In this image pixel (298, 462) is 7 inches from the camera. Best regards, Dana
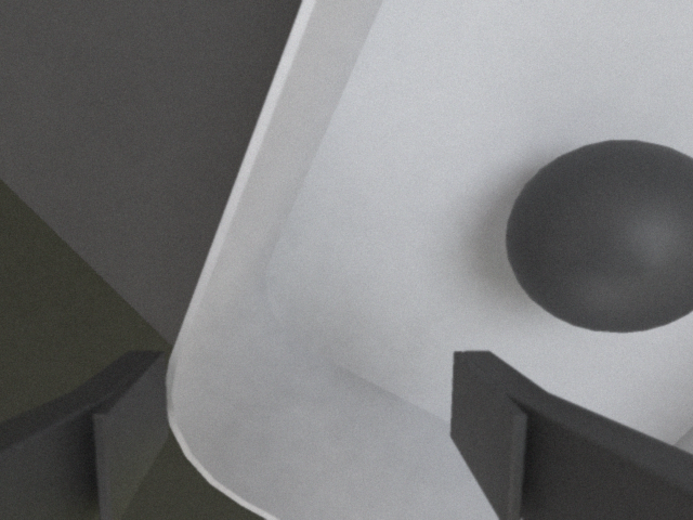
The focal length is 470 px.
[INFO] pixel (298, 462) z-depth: 7 inches
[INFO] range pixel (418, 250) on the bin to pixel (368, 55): 3.4 inches
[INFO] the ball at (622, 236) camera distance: 5.6 inches
